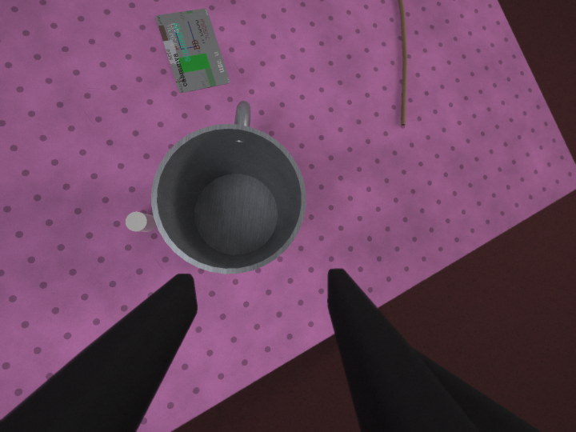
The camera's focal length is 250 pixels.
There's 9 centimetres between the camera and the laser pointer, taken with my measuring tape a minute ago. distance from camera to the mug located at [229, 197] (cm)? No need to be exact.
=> about 26 centimetres
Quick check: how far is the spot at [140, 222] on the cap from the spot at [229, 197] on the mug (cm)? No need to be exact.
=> about 8 centimetres
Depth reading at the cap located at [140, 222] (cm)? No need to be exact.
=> about 22 centimetres
